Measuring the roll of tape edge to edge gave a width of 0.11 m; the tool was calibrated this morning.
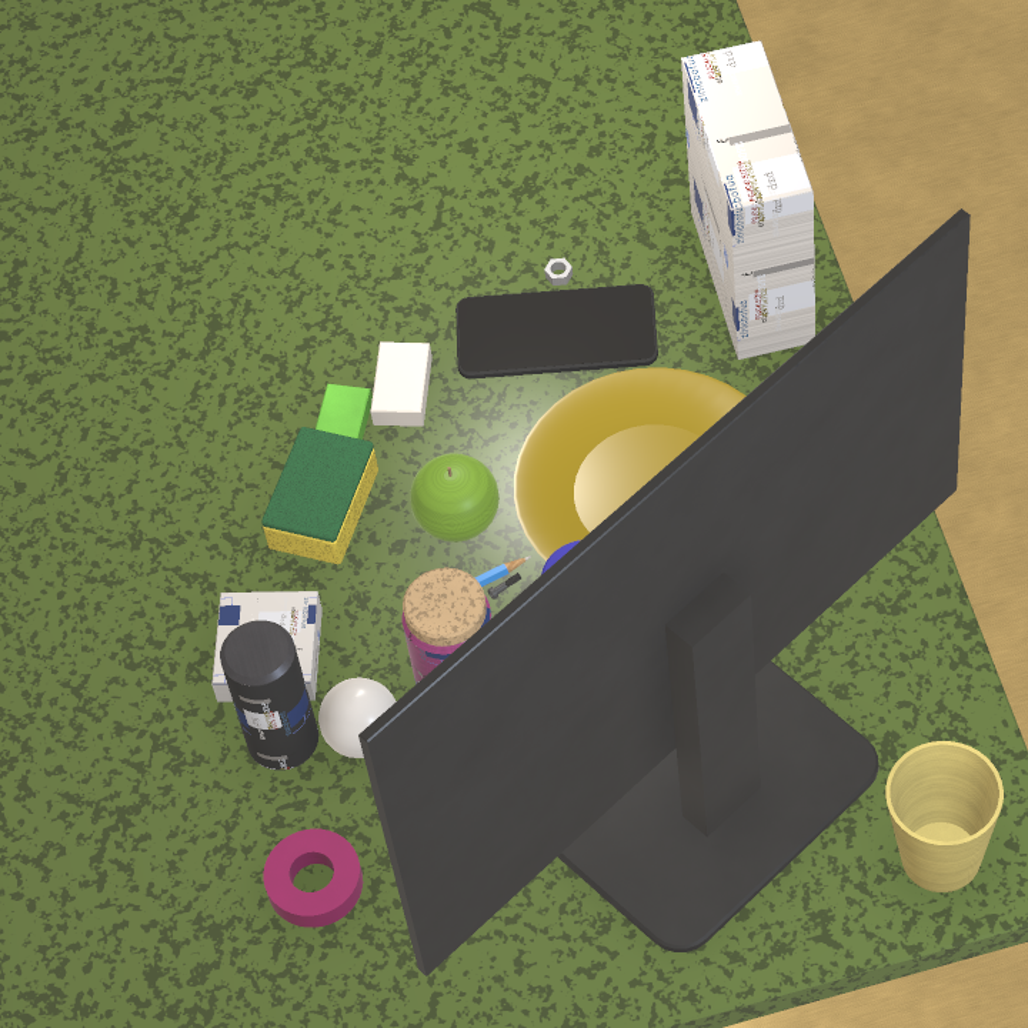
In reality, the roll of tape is 0.11 m wide.
